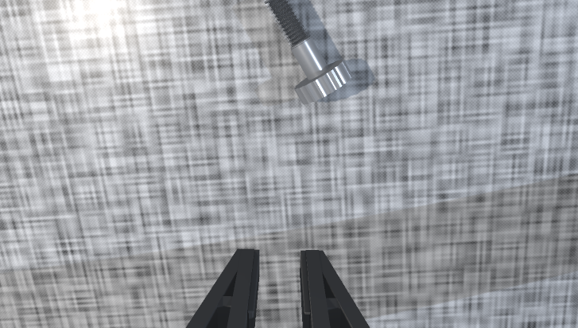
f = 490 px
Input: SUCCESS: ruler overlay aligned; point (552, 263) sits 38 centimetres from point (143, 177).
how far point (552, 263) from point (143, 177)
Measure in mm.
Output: 380mm
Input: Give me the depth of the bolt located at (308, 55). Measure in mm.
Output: approximately 366mm
